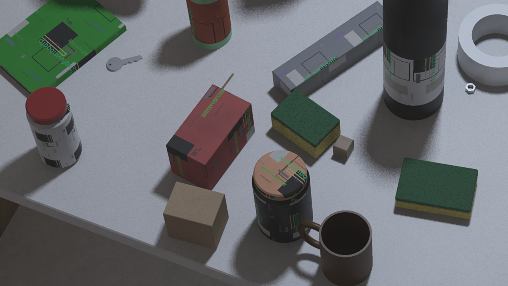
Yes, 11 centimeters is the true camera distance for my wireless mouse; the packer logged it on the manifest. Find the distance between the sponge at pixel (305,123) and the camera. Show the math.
True size ≈ 9.4 cm
Endpoints: (279, 104), (332, 142)
Apparent size = √((332 - 279)² + (142 - 104)²) = 65 px
Focal length ≈ 1610 px
Depth = focal length · true size / apparent size = 1610 · 9.4 / 65 = 232.8 cm
